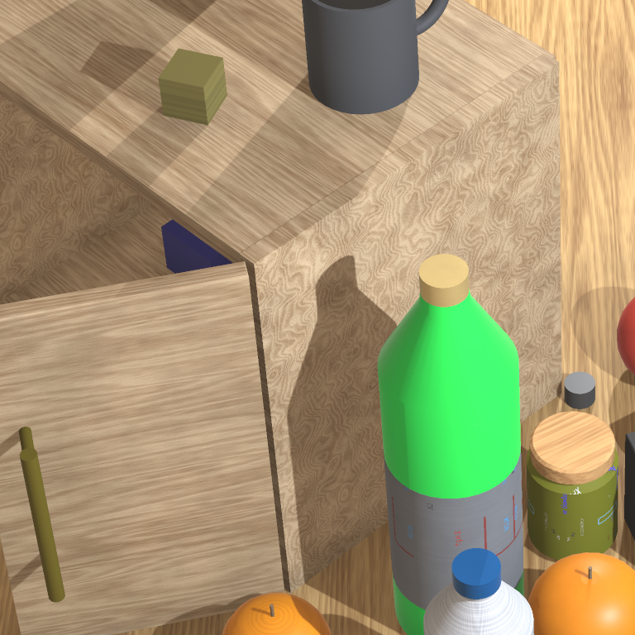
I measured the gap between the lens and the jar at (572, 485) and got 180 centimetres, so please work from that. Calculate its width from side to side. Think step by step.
Distance ≈ 180.0 cm (given)
Edges: (527, 485), (618, 485)
Size in the image = 618 - 527 = 91 px
Focal length ≈ 2830 px
Actual size = distance * size in the image / focal length = 180.0 * 91 / 2830 = 5.8 cm
